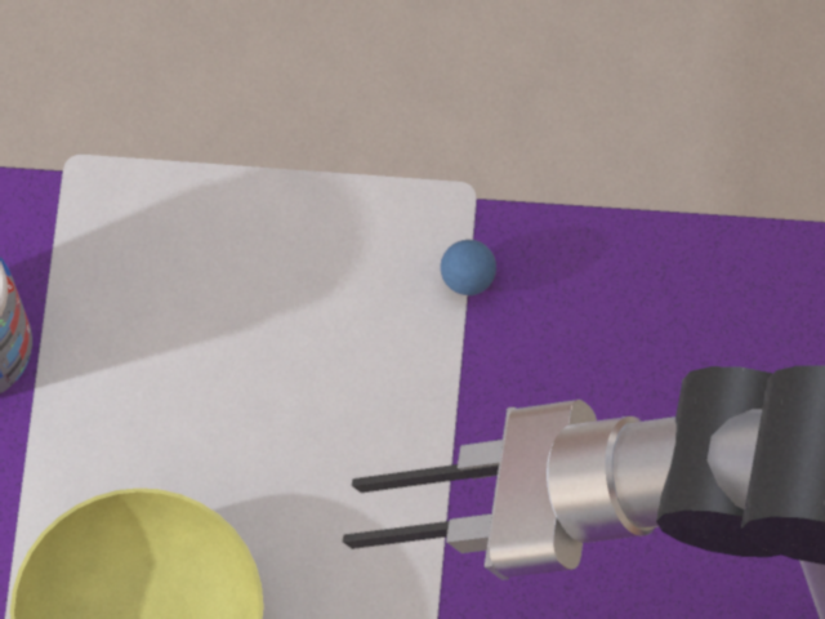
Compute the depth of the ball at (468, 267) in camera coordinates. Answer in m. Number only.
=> 2.93
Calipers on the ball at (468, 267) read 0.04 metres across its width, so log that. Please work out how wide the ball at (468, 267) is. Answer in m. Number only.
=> 0.04
